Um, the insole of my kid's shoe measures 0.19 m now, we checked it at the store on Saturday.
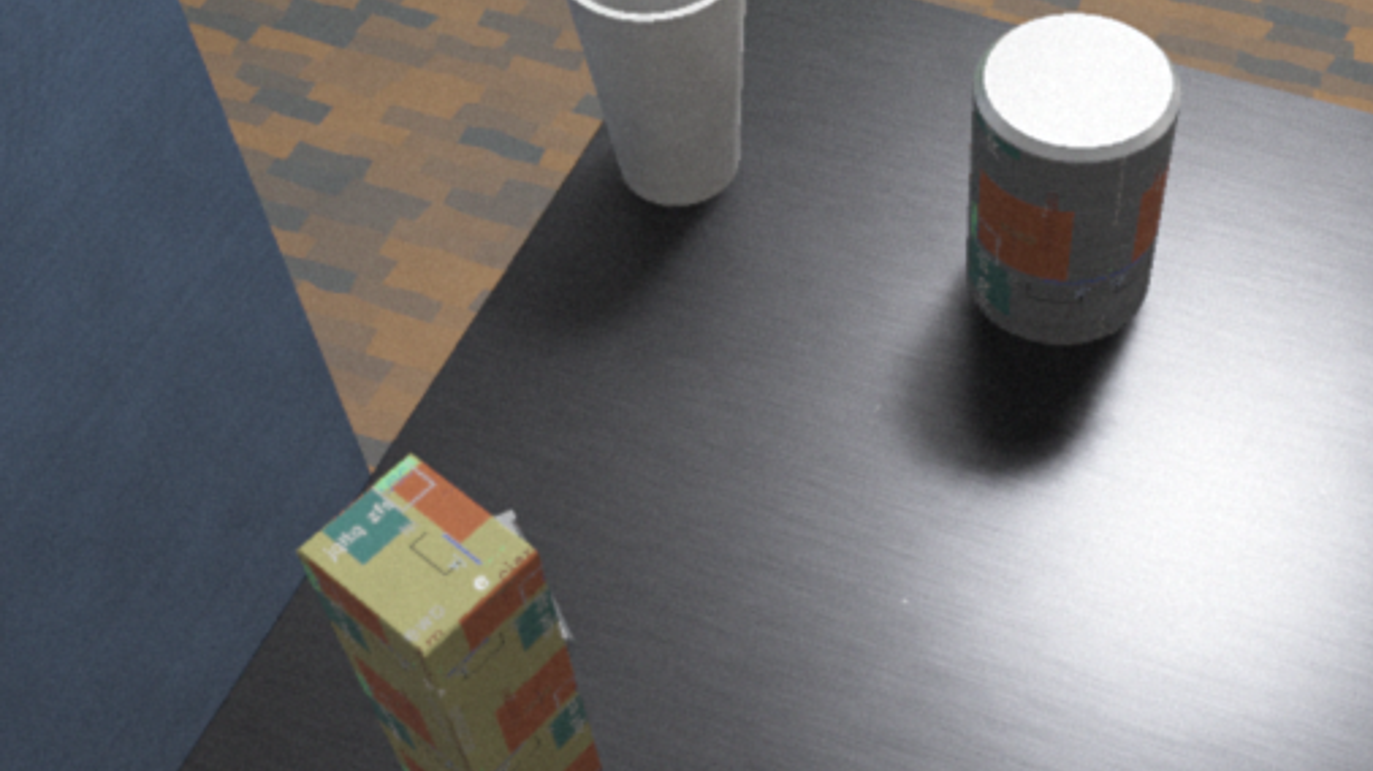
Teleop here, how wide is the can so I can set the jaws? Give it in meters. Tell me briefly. roughly 0.071 m
